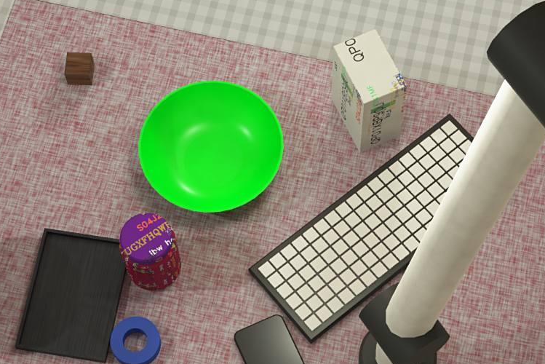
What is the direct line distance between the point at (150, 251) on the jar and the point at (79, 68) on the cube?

~33.2 cm

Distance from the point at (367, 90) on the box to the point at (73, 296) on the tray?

~47.4 cm

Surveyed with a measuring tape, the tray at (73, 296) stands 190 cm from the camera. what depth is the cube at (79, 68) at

~200 cm

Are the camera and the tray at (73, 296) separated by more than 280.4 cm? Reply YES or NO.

NO

